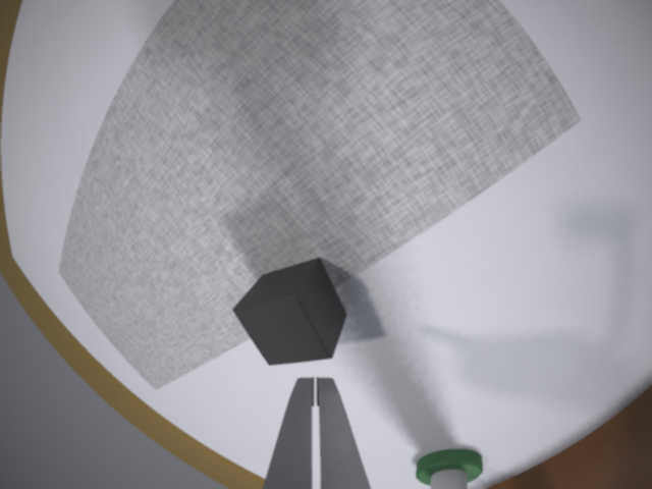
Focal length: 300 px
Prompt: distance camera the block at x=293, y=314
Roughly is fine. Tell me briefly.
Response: 18 centimetres or so.

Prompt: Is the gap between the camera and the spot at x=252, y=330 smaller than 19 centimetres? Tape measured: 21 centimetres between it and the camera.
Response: no

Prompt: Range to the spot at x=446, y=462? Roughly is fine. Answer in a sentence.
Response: The camera is 29 centimetres from the spot at x=446, y=462.

